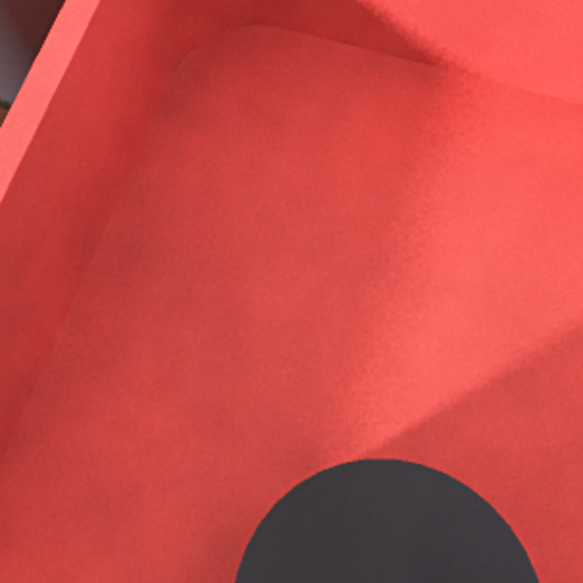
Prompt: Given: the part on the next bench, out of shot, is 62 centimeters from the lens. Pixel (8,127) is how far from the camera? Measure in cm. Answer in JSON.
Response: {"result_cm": 14.3}

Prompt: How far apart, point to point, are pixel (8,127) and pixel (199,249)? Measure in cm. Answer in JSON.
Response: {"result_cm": 5.9}

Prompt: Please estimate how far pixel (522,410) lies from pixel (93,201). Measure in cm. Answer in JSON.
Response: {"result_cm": 10.7}

